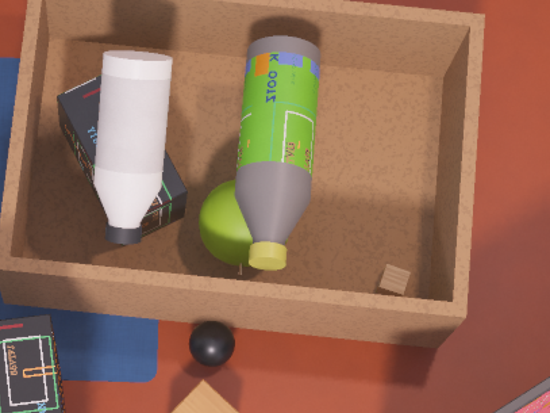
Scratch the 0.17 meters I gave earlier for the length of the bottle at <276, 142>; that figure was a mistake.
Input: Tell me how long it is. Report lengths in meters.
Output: That's around 0.19 meters.
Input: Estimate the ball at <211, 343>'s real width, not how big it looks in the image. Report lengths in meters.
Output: I'd put it at 0.04 meters.
